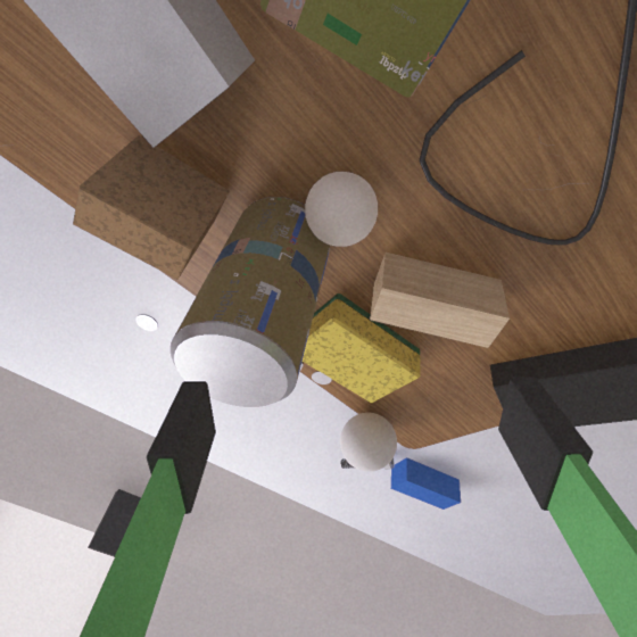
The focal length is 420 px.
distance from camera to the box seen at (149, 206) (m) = 0.23
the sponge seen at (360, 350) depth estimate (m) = 0.32
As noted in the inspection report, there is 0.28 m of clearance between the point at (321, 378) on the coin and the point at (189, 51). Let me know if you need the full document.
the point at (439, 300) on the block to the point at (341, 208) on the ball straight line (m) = 0.09
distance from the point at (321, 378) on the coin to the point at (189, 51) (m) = 0.28
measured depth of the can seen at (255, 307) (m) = 0.19
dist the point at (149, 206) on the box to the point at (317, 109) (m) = 0.1
